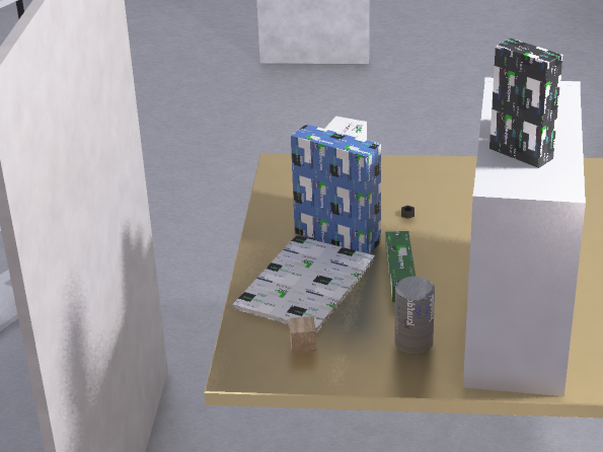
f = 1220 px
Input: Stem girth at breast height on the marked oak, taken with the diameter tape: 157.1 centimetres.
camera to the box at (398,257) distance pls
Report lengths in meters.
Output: 2.26 m
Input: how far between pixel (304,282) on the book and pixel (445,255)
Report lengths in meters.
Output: 0.28 m
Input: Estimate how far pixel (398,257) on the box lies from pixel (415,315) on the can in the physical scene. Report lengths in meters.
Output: 0.25 m
